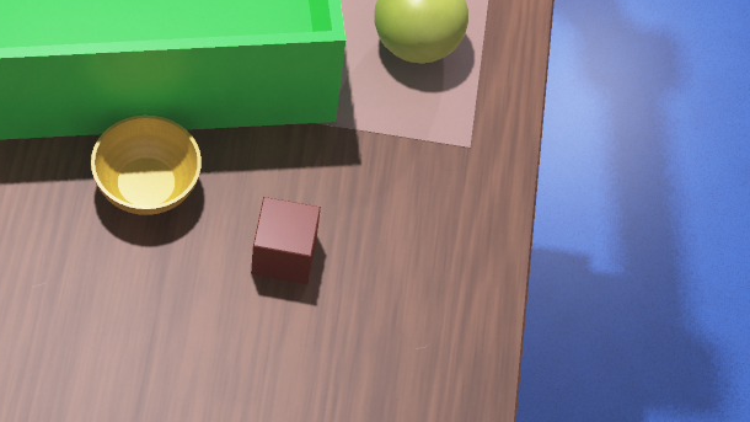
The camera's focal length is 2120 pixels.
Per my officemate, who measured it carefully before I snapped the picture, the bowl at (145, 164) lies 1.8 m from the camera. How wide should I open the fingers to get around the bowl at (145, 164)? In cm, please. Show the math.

Distance from the camera ≈ 180.0 cm (your figure)
Opposite edges: (91, 165), (199, 165)
Size in the image = 199 - 91 = 108 px
Real size = distance from the camera · size in the image / focal length = 180.0 · 108 / 2120 = 9.2 cm
